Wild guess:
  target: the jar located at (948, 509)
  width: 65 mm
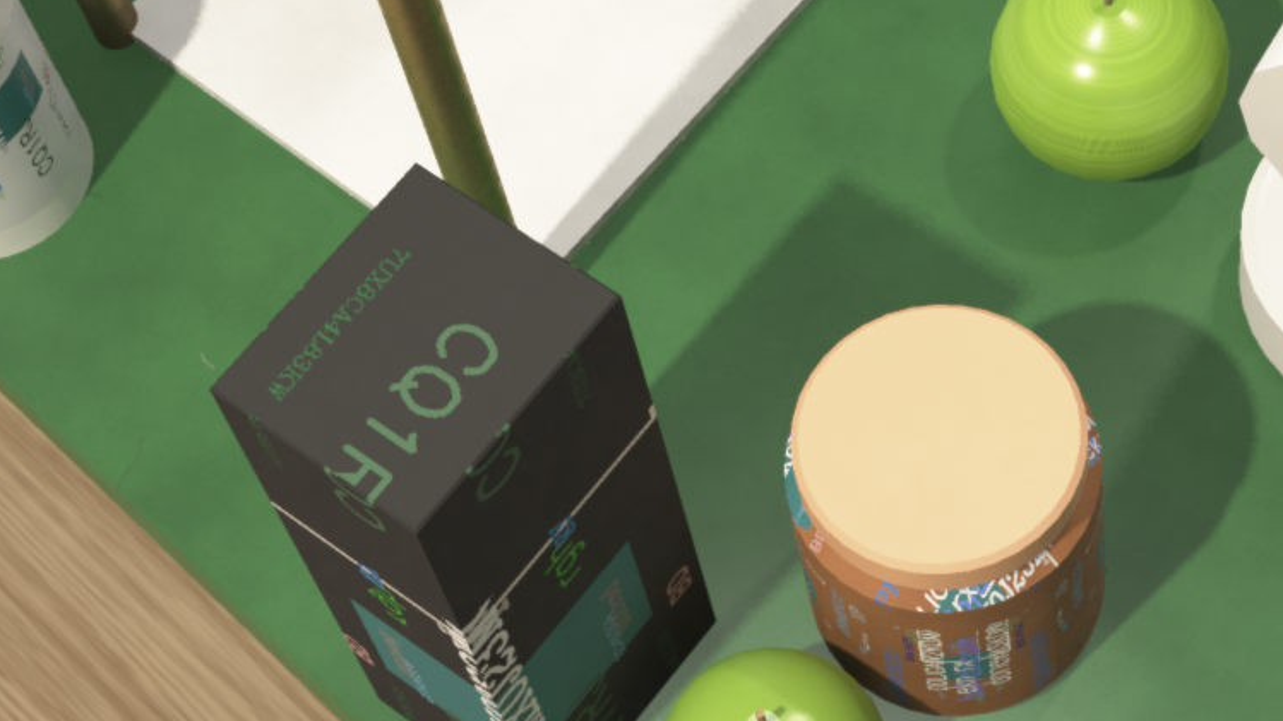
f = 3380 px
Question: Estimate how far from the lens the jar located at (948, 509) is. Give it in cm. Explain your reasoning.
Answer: Physical span: about 8.3 cm
Edges: (796, 529), (1102, 491)
Span in pixels = sqrt((1102 - 796)^2 + (529 - 491)^2) = 308 px
Distance from the camera = focal length * physical span / span in pixels = 3380 * 8.3 / 308 = 91.1 cm
